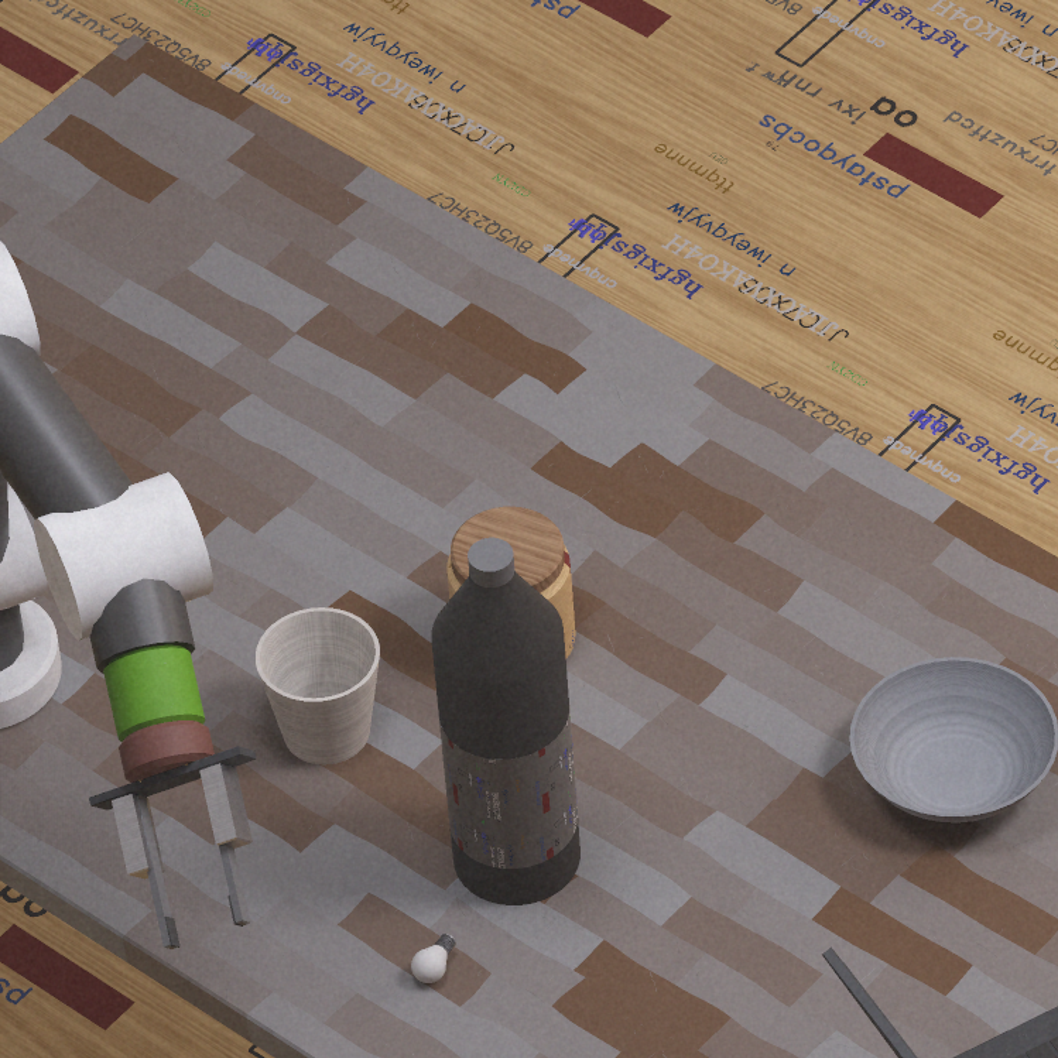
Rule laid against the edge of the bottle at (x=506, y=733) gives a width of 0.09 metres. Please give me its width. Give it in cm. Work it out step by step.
Physical size = 9.0 cm, as given
So the width is 9.0 cm.
